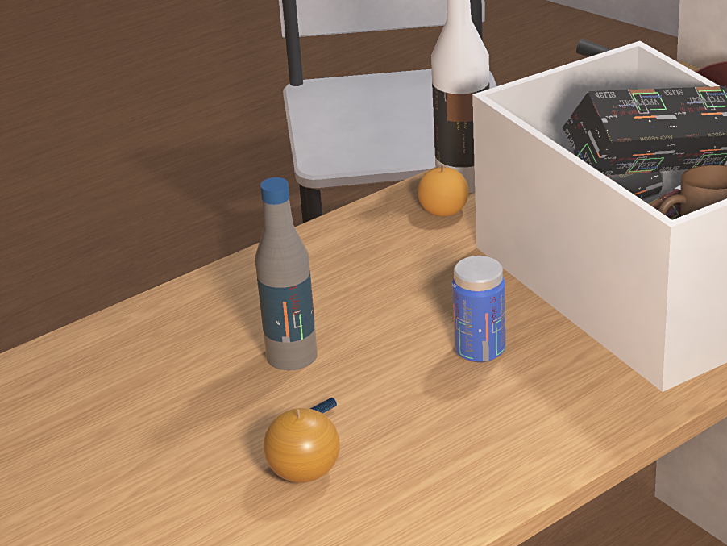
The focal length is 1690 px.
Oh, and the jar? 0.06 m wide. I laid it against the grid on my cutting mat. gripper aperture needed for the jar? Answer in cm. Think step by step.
Physical size = 6.0 cm, as given
So the width is 6.0 cm.
